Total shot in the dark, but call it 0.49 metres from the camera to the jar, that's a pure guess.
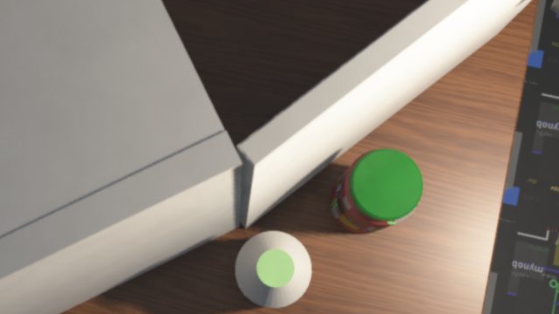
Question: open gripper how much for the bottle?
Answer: The true width of the bottle is 0.062 metres.

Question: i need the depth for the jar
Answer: The jar is at a depth of 0.766 metres.

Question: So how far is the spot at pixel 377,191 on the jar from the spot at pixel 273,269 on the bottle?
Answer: From the spot at pixel 377,191 on the jar to the spot at pixel 273,269 on the bottle it is 0.104 metres.

